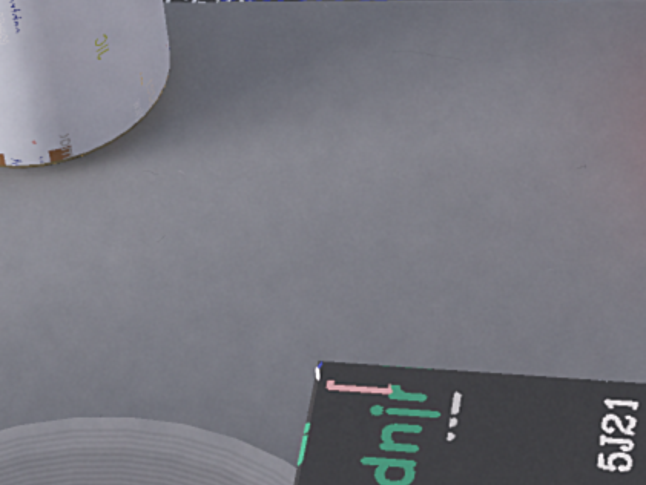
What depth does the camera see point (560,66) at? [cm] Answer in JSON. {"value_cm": 81}
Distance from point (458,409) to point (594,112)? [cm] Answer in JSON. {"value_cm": 33.5}
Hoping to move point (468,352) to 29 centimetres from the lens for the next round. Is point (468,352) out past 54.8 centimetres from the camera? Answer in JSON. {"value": true}
